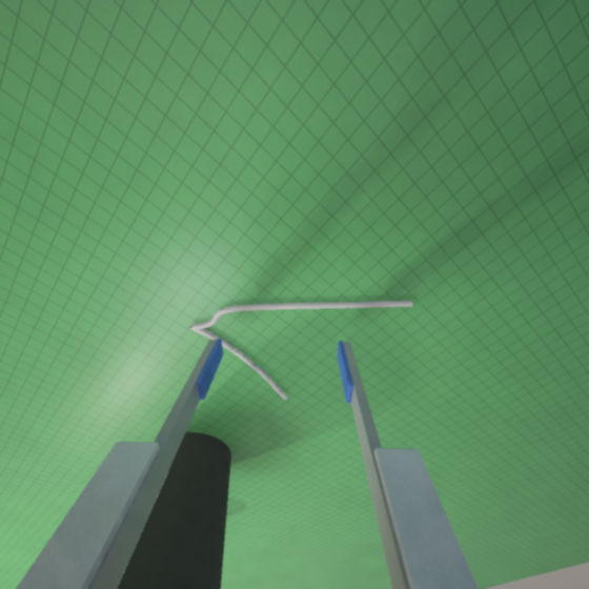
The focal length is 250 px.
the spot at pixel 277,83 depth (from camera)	10.2 cm
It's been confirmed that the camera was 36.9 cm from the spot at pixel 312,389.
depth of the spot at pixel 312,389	36.9 cm
